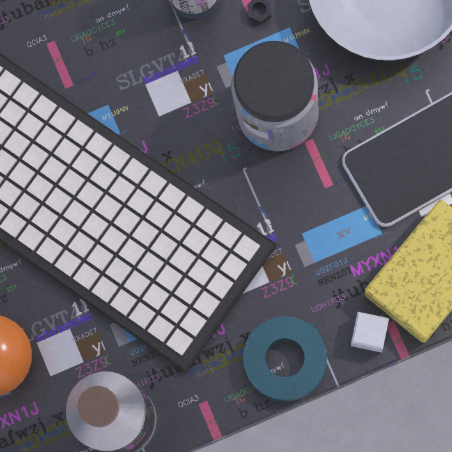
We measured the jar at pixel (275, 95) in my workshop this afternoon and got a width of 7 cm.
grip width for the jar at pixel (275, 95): 7 cm
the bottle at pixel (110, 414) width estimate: 6 cm
